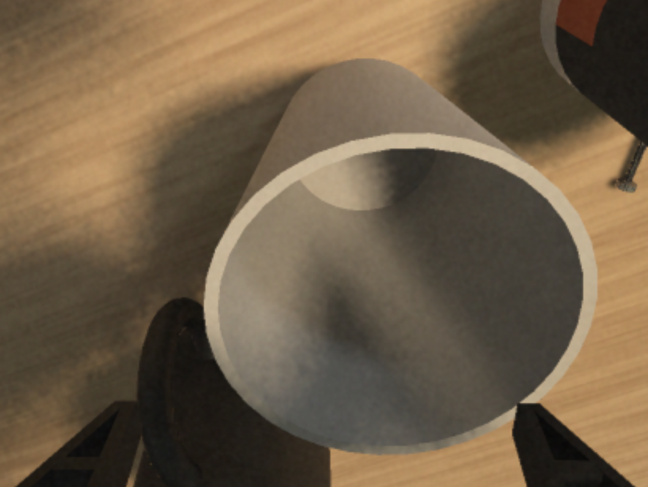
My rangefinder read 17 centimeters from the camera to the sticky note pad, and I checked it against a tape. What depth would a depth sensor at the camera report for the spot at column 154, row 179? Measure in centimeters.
Close to 23.5 cm.

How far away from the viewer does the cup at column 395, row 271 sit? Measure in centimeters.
Approximately 21.1 cm.

